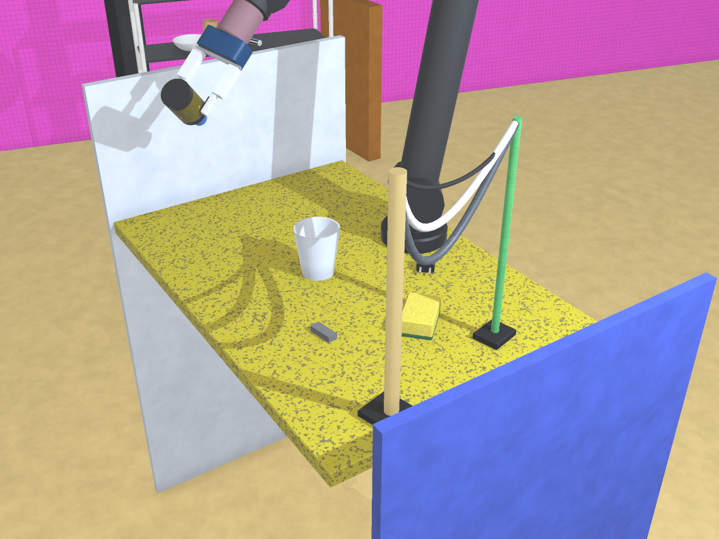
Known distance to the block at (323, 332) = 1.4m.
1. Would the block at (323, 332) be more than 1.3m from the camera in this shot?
yes
